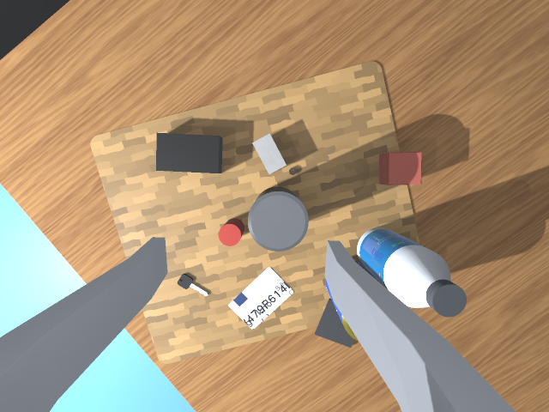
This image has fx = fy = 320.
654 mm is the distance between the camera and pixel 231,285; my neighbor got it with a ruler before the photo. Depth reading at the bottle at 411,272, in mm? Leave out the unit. 437
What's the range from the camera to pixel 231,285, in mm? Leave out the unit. 654
